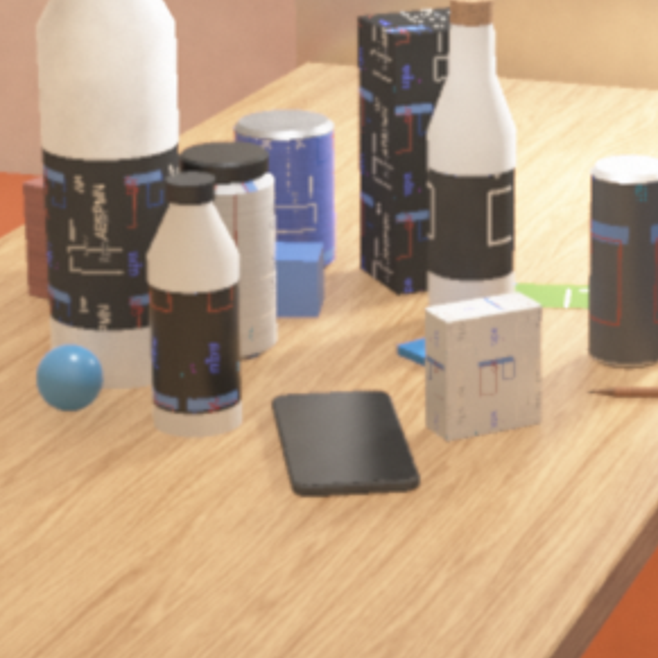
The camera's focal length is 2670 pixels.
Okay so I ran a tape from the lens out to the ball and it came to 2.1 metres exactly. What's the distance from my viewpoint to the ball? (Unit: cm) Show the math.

Depth: about 210.0 cm (as stated)
So the depth is 210.0 cm.
